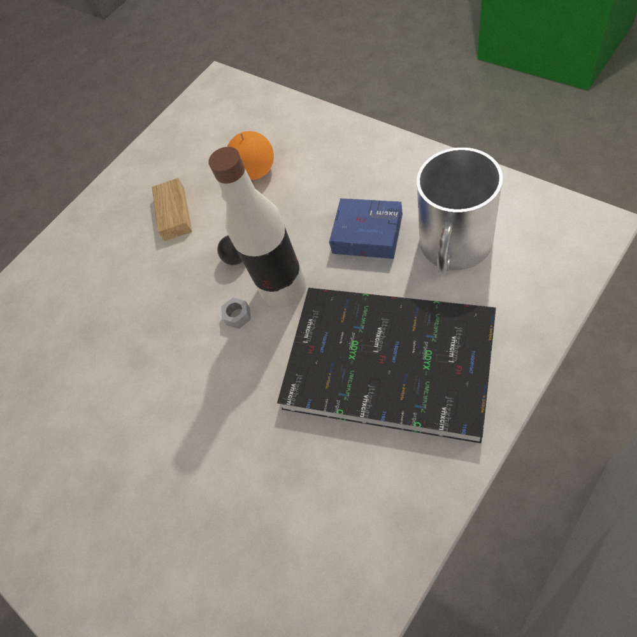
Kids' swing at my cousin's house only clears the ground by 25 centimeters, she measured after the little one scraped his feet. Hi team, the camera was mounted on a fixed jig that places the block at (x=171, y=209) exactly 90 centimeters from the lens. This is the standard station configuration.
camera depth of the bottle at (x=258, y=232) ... 65.9 centimeters.
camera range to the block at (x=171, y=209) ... 90 centimeters.
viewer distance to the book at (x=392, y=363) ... 70.5 centimeters.
